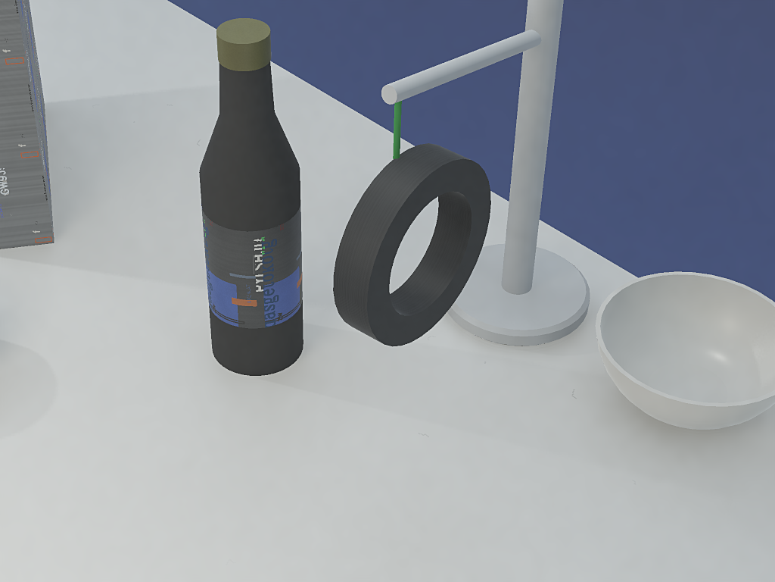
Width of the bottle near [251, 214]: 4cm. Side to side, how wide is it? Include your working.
True size ≈ 4.0 cm (given)
No estimate is needed, so the answer is 4.0 cm.
